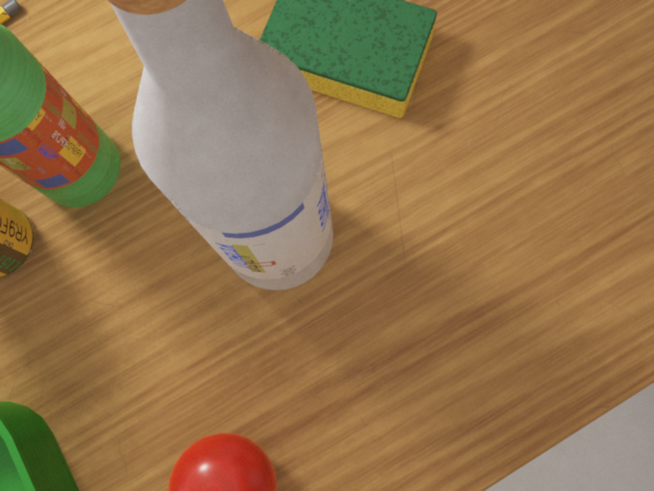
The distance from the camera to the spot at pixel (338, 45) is 0.44 metres.
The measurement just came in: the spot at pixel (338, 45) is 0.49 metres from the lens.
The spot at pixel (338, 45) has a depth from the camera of 0.49 metres.
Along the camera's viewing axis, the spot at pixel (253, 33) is 0.54 metres out.
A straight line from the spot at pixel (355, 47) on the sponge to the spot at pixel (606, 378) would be 0.3 metres long.
